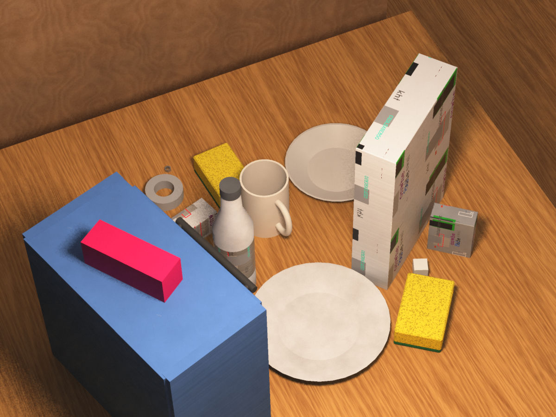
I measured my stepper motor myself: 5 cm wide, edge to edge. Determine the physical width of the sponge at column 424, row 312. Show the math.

Depth ≈ 216.0 cm
Endpoints: (400, 307), (448, 317)
Apparent size = √((448 - 400)² + (317 - 307)²) = 49 px
Focal length ≈ 1480 px
Real size = depth × apparent size / focal length = 216.0 × 49 / 1480 = 7.2 cm
